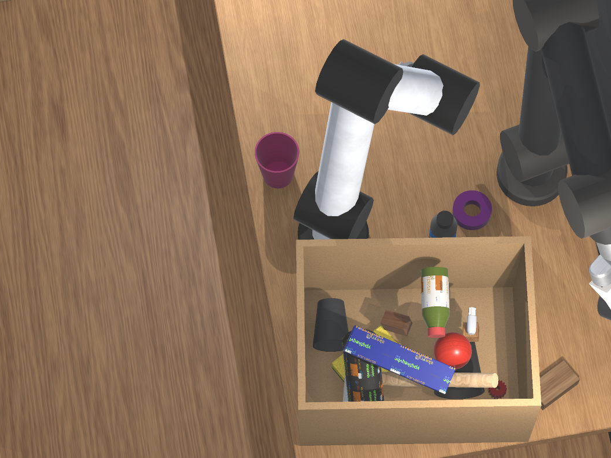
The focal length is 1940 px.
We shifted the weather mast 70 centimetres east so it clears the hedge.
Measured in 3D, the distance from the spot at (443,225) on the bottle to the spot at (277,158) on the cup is 35 centimetres.
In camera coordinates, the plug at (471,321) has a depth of 335 centimetres.
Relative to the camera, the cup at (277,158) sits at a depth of 359 centimetres.
